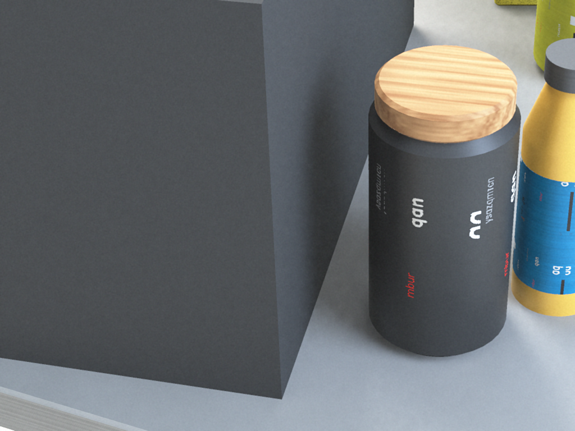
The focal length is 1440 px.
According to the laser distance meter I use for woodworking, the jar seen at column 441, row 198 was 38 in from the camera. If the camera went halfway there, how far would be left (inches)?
19 in
